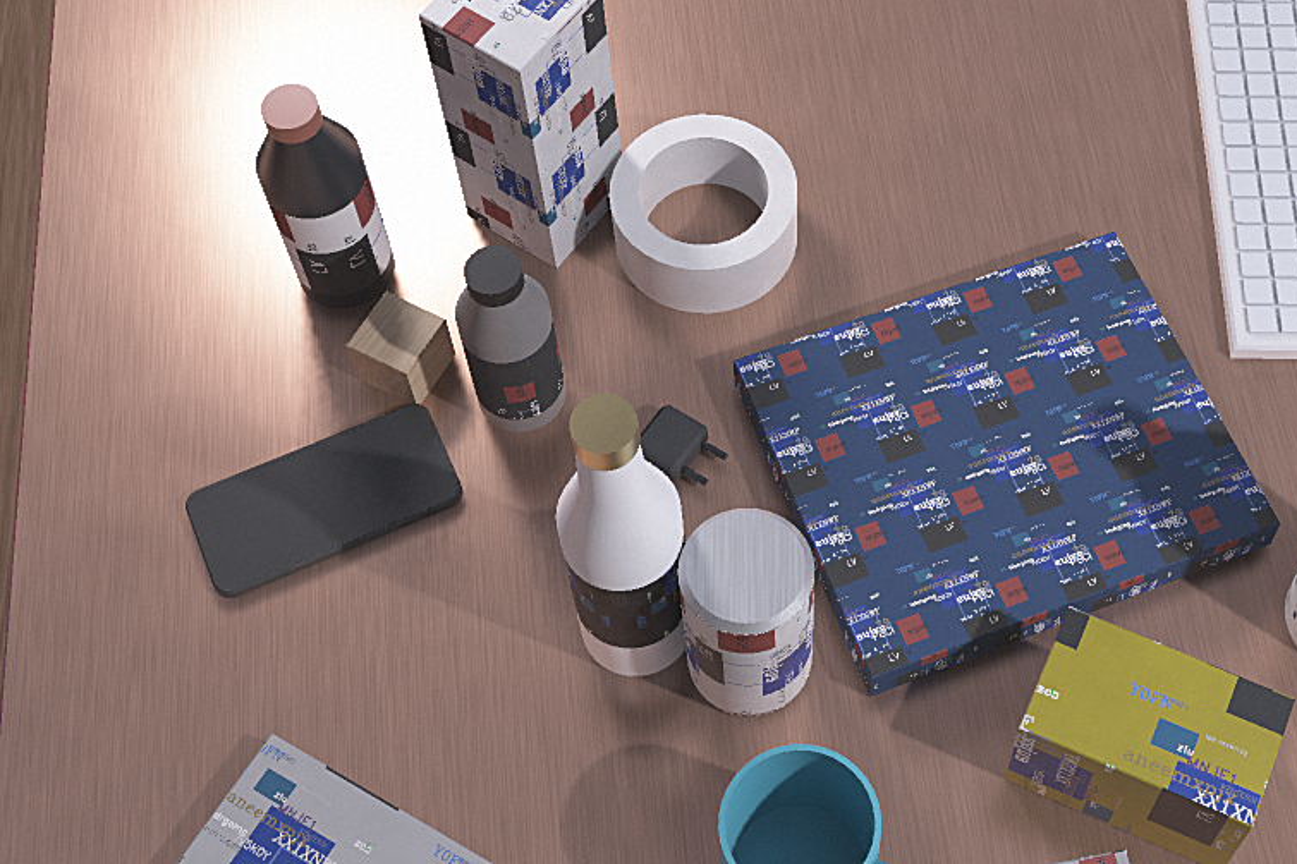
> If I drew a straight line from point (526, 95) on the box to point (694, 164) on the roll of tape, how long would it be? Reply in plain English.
About 0.179 m, straight-line.
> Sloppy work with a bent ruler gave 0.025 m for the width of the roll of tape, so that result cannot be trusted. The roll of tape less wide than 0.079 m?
Nope
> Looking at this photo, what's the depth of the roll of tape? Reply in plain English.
That's 1.201 m.
